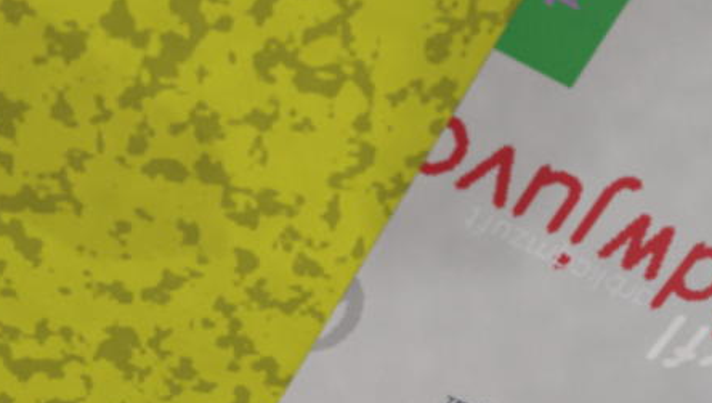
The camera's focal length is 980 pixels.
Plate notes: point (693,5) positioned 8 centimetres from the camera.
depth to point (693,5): 8 centimetres
